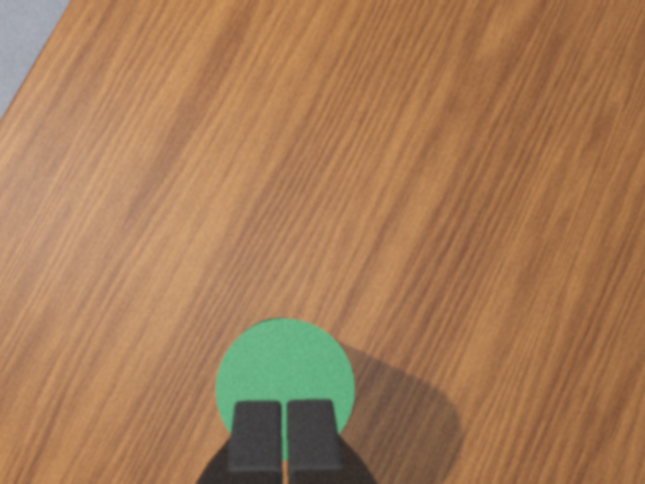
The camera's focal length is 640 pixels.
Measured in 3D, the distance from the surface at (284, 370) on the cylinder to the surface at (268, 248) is 0.093 metres.
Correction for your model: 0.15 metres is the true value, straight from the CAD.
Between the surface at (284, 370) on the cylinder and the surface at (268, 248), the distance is 0.15 metres.
